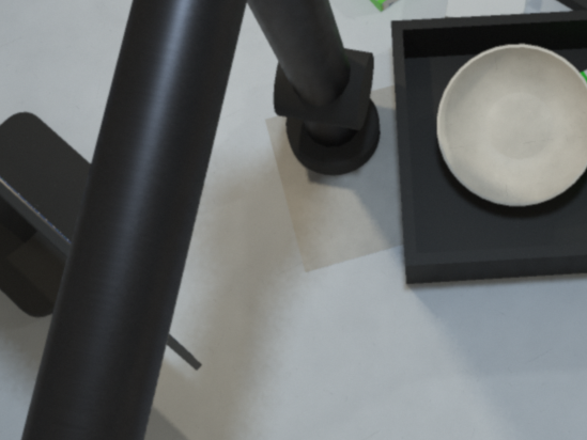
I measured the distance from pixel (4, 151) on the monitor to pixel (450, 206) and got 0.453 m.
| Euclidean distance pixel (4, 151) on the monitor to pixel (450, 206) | 0.453 m |
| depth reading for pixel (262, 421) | 0.937 m |
